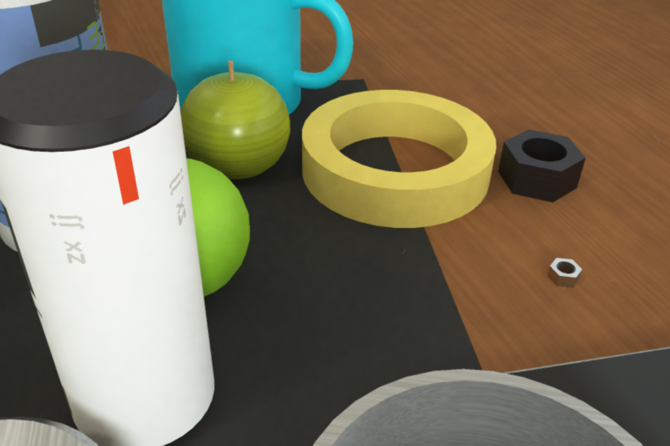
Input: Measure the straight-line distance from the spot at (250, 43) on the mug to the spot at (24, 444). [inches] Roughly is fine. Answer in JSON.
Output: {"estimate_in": 10}
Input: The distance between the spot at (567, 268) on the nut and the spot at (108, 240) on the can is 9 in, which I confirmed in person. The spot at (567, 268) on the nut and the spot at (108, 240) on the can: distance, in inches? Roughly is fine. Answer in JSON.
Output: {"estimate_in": 9}
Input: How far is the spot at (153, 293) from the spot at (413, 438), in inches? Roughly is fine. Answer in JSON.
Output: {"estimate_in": 4}
